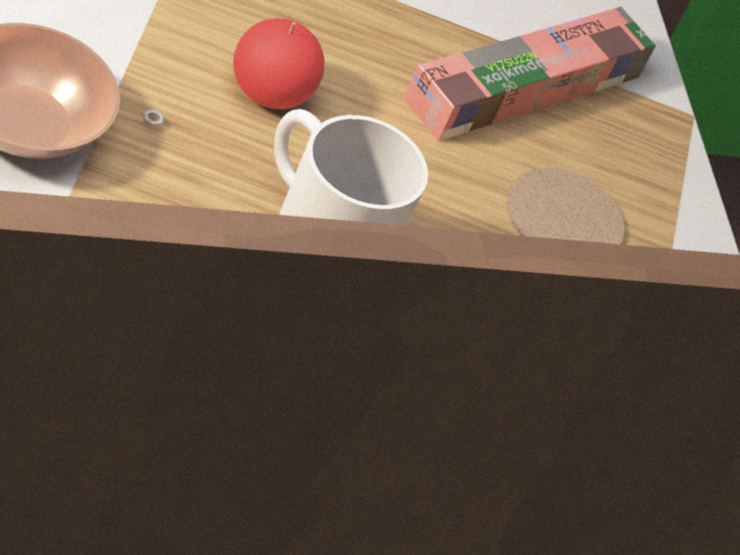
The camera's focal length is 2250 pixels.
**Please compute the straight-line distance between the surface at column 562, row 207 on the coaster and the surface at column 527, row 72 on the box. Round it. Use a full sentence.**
Measured in 3D, the distance from the surface at column 562, row 207 on the coaster to the surface at column 527, row 72 on the box is 11 cm.

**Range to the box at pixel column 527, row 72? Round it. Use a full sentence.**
Along the camera's viewing axis, the box at pixel column 527, row 72 is 168 cm out.

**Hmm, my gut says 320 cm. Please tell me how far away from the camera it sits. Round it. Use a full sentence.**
The distance between the lens and the box at pixel column 527, row 72 is 168 cm.

